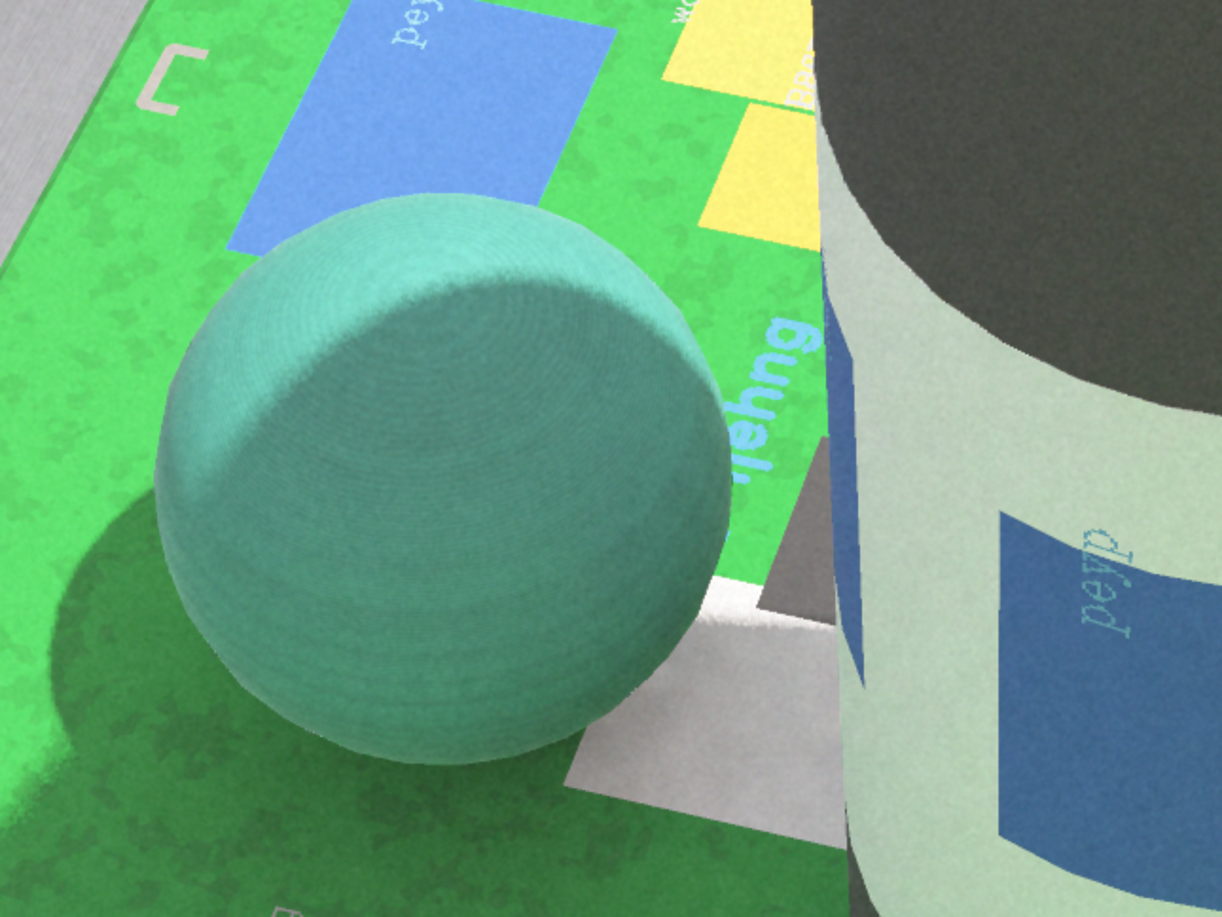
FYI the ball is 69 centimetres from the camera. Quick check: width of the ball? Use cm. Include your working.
Depth ≈ 69.0 cm (your figure)
Opposite edges: (186, 608), (699, 351)
Size in pixels = √((699 - 186)² + (608 - 351)²) = 574 px
Focal length ≈ 4650 px
True size = depth · size in pixels / focal length = 69.0 · 574 / 4650 = 8.5 cm
